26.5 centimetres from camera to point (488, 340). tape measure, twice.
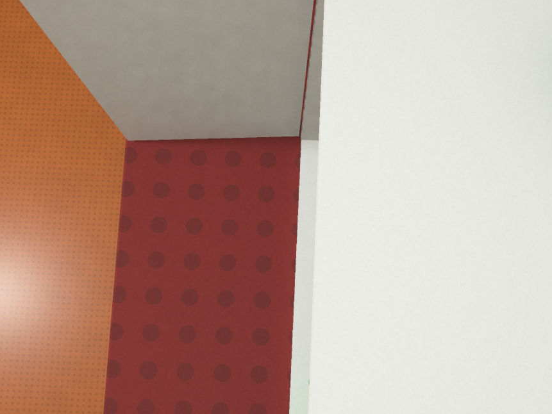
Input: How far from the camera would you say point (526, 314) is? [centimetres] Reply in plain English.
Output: The camera is 26.7 centimetres from point (526, 314).
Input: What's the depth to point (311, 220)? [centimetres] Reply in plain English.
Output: 62.7 centimetres from the camera.
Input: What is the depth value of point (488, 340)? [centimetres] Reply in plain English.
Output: The camera is 26.5 centimetres from point (488, 340).
